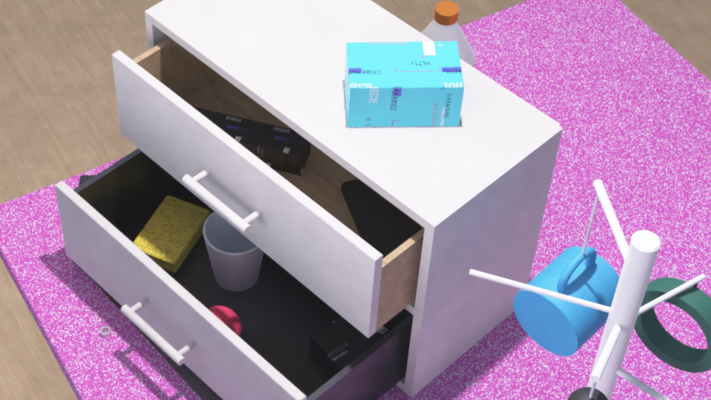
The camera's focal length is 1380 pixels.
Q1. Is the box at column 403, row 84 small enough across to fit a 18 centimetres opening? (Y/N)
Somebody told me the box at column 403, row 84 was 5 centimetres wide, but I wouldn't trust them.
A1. Y.

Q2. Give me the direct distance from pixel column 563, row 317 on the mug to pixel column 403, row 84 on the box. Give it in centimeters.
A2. Roughly 31 centimetres.

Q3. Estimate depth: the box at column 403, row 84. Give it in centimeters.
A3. Roughly 154 centimetres.

